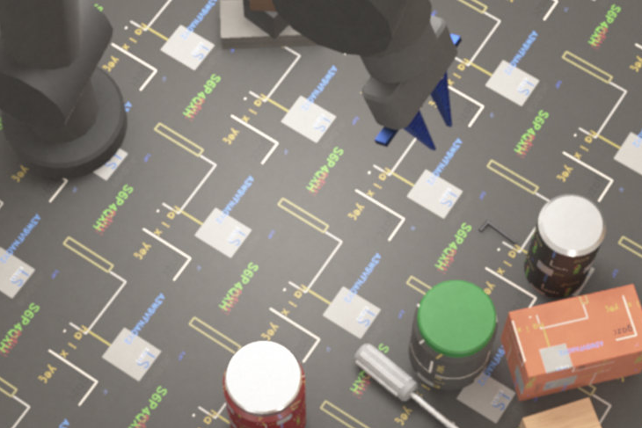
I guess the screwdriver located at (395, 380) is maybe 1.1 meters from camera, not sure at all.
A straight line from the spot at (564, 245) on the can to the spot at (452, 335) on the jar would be 0.14 meters long.
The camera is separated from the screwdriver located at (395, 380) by 1.51 meters.
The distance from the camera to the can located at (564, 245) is 1.47 meters.
